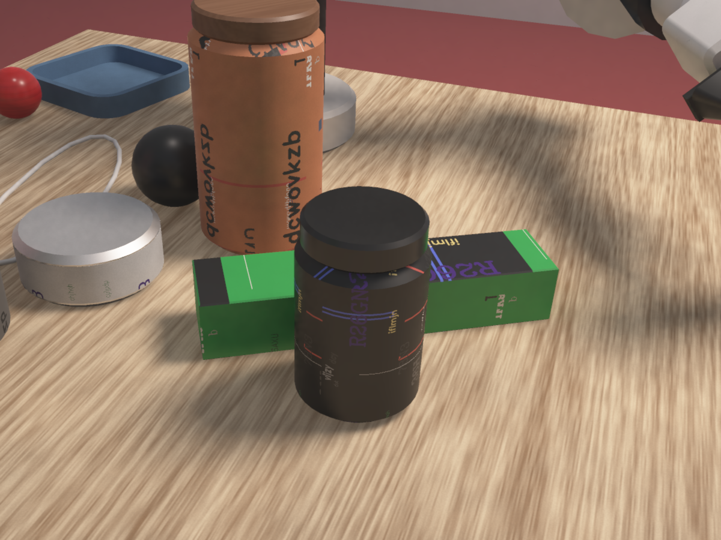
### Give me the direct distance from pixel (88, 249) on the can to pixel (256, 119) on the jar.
4.8 inches.

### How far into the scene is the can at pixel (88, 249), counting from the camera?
18.6 inches.

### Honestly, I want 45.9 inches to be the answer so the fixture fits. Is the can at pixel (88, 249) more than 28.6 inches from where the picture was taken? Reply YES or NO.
NO.

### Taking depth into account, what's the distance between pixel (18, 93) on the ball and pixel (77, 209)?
9.1 inches.

